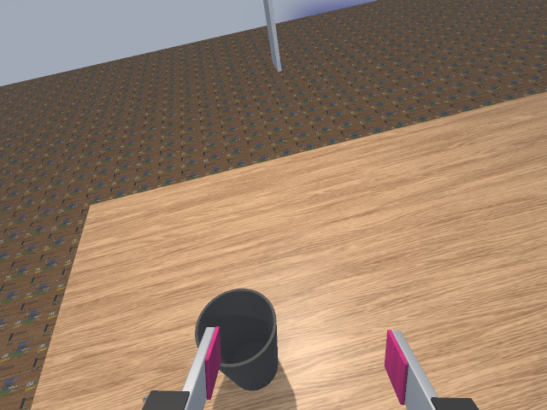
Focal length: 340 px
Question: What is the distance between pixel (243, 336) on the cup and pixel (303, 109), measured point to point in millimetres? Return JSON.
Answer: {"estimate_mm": 2277}

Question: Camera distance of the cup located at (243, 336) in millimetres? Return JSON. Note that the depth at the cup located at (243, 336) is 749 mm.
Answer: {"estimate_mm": 749}

